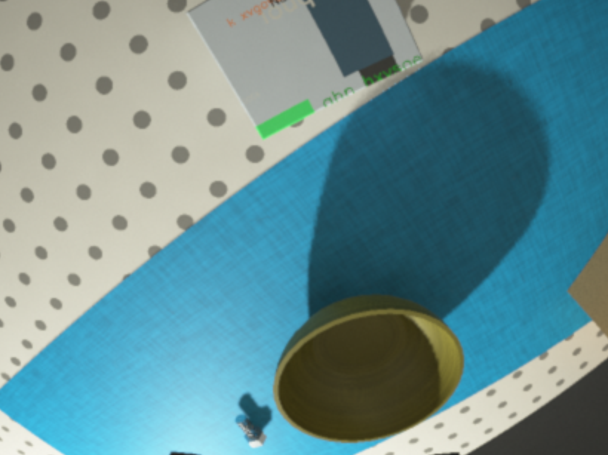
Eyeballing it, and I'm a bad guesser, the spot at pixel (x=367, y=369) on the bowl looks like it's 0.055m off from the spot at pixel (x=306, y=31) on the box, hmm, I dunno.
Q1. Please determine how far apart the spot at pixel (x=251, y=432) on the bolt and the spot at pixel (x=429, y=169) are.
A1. 0.242m

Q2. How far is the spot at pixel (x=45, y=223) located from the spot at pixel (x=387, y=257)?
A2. 0.217m

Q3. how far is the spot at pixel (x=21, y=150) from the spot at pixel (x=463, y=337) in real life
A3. 0.327m

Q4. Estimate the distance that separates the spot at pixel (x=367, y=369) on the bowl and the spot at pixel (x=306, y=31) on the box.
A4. 0.235m

